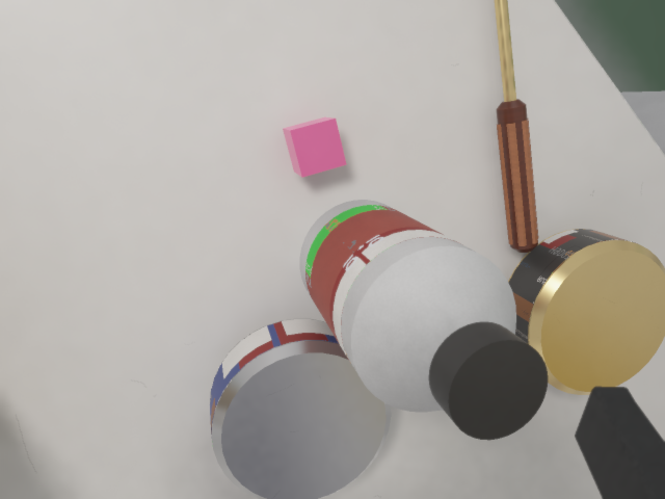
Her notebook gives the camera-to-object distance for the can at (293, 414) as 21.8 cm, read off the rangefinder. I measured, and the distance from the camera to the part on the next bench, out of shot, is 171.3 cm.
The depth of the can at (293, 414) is 21.8 cm.
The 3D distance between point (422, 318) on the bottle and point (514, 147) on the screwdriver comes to 12 cm.
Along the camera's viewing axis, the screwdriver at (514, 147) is 23.2 cm out.
